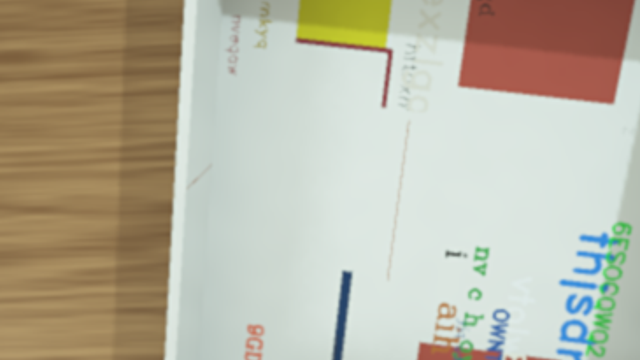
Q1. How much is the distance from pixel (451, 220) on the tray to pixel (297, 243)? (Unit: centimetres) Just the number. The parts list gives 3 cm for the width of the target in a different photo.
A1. 4.9

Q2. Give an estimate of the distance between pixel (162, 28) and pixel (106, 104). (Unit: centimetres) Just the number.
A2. 3

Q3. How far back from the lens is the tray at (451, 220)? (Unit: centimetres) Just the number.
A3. 25

